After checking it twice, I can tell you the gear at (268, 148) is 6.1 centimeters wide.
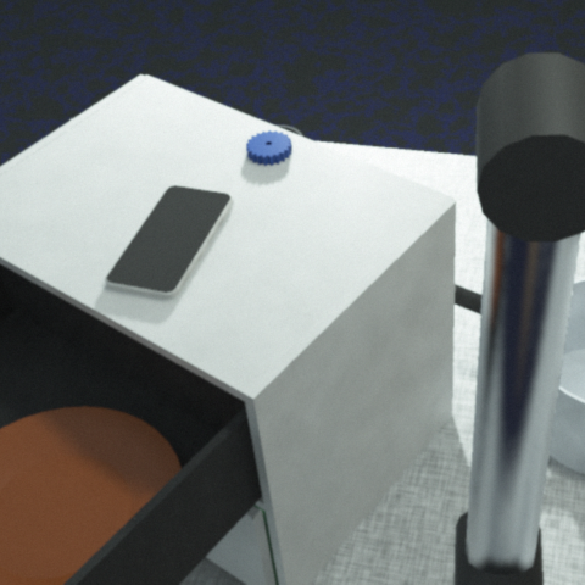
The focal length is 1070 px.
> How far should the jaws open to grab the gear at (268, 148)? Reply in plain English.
Based on your figure, 6.1 centimeters.
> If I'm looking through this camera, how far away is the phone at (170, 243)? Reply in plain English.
The camera is 130.8 centimeters from the phone at (170, 243).
